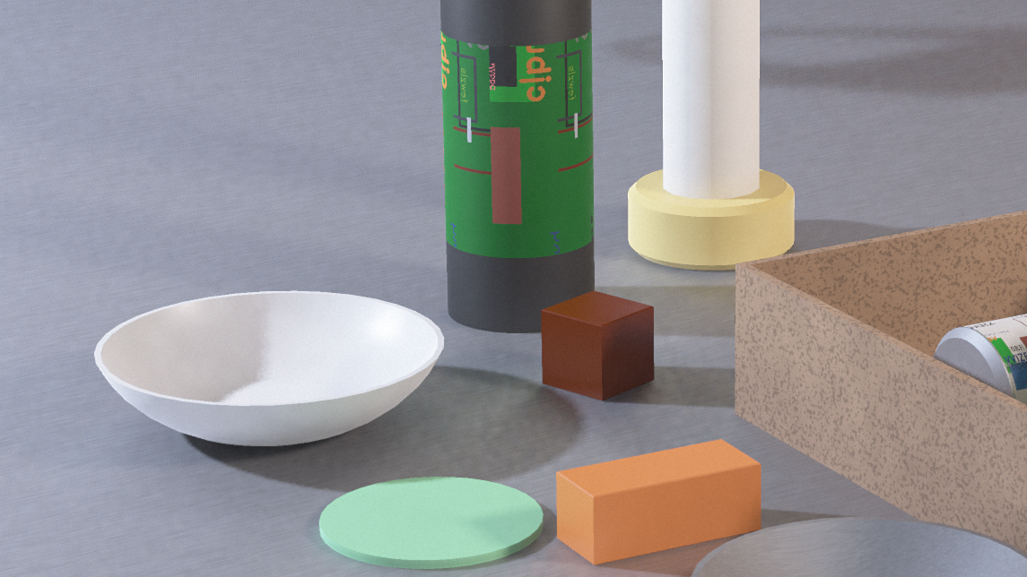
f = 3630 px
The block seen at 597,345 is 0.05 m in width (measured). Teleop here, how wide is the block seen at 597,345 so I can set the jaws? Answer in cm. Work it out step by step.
True size = 5.0 cm, as given
No estimate is needed, so the answer is 5.0 cm.
